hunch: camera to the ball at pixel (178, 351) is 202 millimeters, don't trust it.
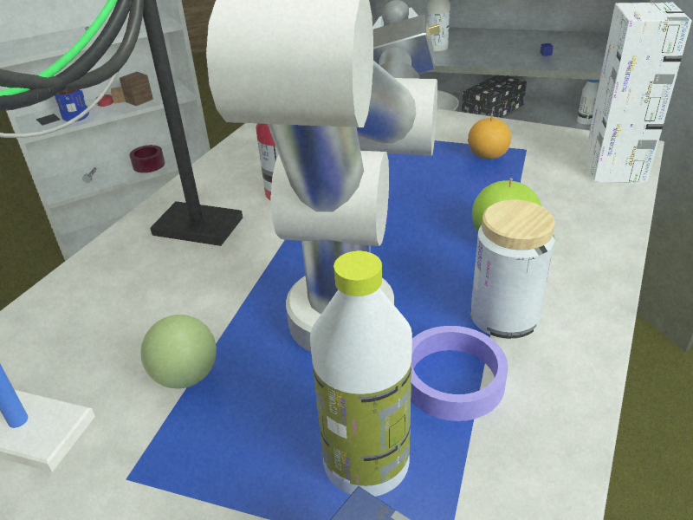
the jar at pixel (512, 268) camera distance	564 millimeters.
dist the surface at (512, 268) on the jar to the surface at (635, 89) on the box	355 millimeters.
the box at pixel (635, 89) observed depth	768 millimeters.
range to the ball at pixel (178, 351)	551 millimeters.
